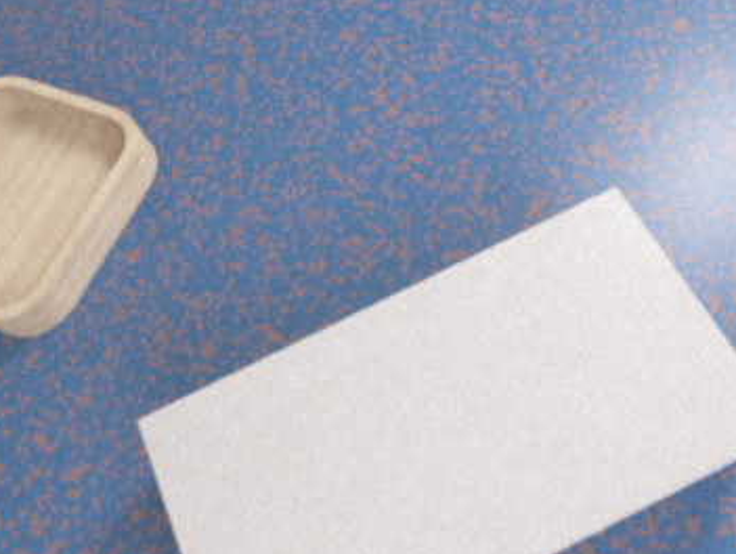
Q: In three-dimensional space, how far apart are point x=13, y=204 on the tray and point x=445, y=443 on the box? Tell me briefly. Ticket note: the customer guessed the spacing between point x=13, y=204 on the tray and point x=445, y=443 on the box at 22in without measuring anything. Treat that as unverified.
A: ~10.6in
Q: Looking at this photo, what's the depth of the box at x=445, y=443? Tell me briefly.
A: Looks like 9in.
